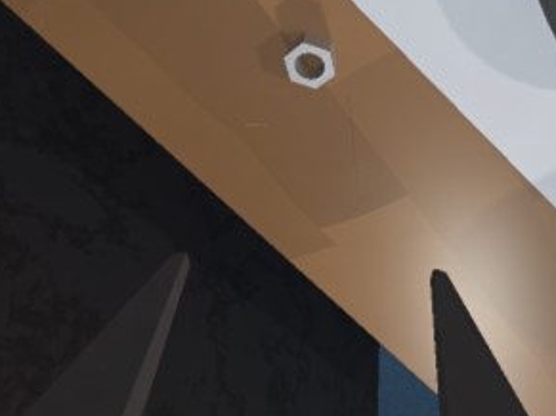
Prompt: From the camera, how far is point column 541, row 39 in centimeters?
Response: It's about 15.5 cm away.

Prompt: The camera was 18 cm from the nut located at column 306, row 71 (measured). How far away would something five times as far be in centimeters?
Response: That would be 90 cm.

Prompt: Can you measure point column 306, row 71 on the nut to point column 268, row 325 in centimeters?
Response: It comes to 57.6 cm.

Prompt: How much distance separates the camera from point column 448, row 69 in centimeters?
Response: The camera is 17.2 cm from point column 448, row 69.

